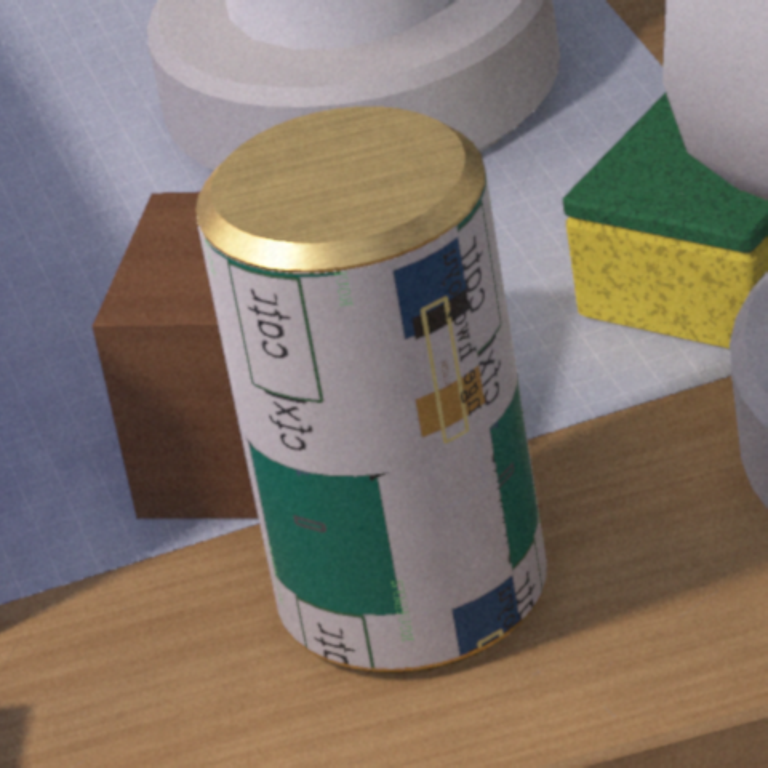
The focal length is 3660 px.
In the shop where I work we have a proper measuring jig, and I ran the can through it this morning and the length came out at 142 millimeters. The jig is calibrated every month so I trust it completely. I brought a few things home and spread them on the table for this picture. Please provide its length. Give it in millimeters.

The span of the can along its longest direction is 142 mm.

